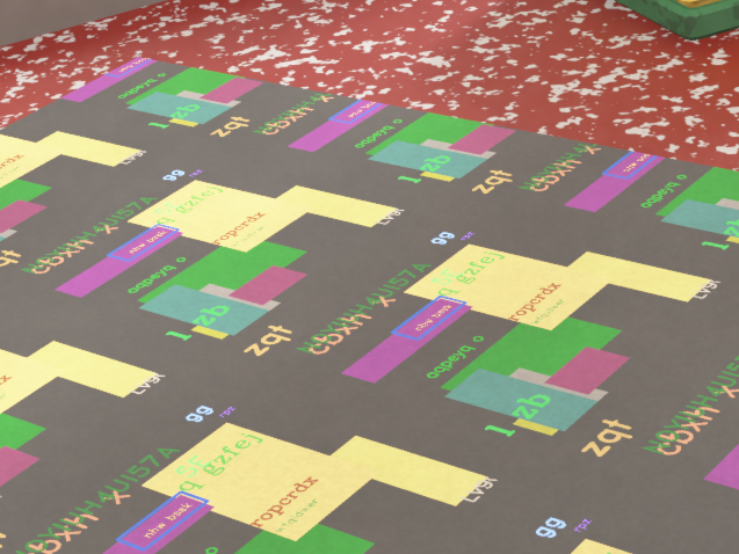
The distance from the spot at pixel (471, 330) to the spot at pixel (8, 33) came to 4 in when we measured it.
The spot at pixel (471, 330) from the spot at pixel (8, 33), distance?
4 in
